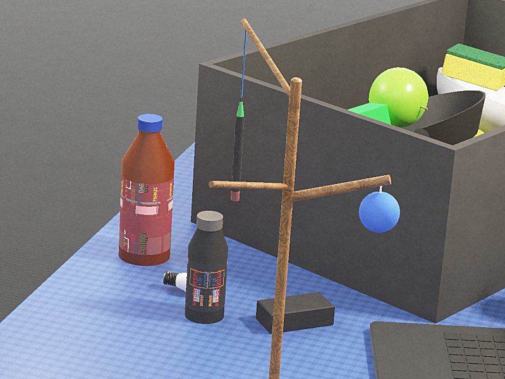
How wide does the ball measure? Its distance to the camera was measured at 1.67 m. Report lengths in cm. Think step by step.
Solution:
Distance from the camera: about 167.0 cm (as stated)
Opposite edges: (359, 212), (399, 212)
Size in pixels = 399 - 359 = 40 px
Focal length: about 1730 px
True size = distance from the camera * size in pixels / focal length = 167.0 * 40 / 1730 = 3.9 cm
